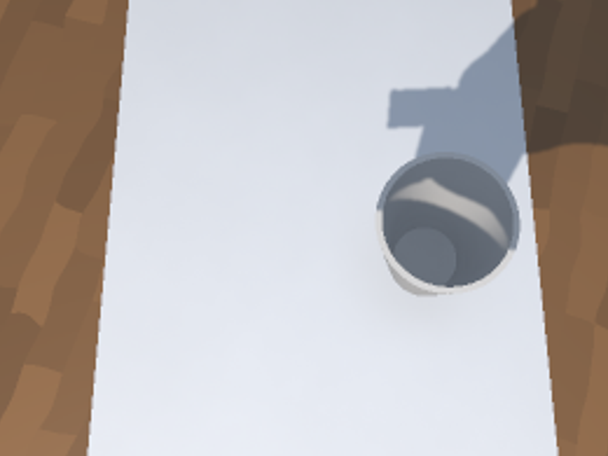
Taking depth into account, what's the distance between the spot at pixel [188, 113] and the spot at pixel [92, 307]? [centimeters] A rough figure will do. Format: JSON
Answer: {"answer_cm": 14}
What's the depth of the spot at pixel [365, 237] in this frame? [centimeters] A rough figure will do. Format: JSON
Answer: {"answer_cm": 37}
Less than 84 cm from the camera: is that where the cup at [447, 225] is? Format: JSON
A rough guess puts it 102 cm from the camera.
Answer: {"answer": true}
